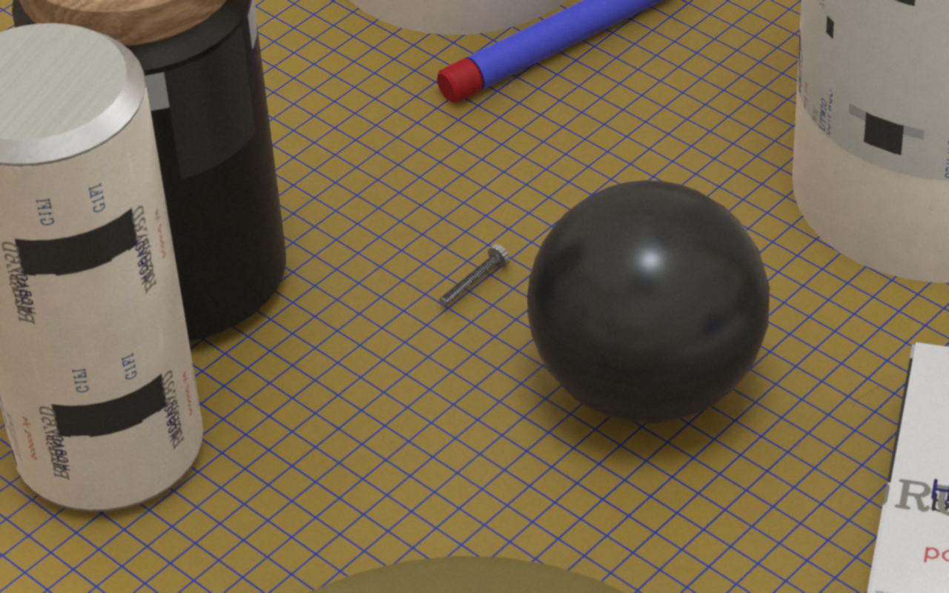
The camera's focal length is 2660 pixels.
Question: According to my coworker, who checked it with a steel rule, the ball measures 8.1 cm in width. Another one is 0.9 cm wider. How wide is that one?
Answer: 9 cm

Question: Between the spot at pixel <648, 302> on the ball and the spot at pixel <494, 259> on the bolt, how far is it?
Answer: 12.3 cm

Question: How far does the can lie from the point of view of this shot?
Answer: 82.7 cm

